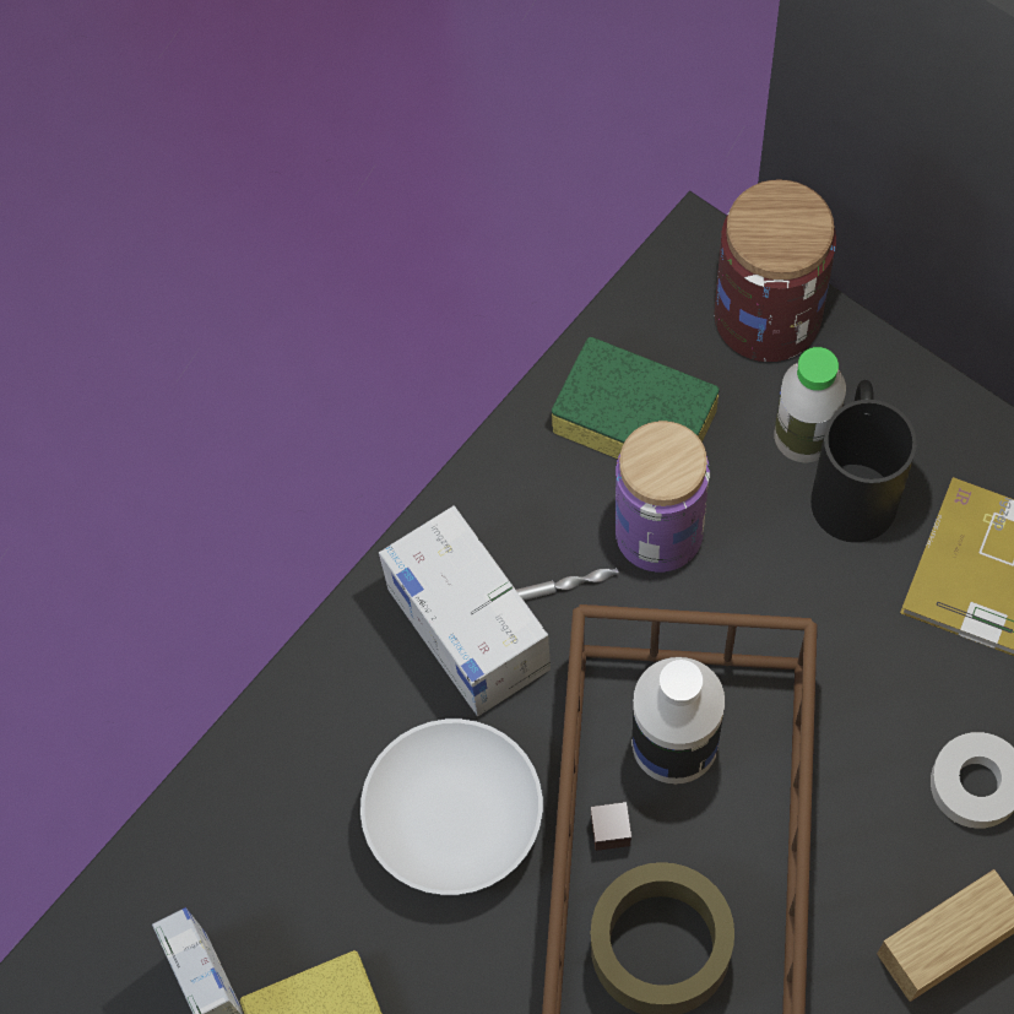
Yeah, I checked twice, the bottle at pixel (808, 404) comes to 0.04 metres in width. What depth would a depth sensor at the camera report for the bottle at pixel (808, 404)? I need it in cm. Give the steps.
Real size ≈ 4.0 cm (your figure)
Edge pixels: (780, 398), (838, 410)
Size in the image = √((838 - 780)² + (410 - 398)²) = 59 px
Focal length ≈ 2150 px
Distance from the camera = focal length · real size / size in the image = 2150 · 4.0 / 59 = 145.8 cm
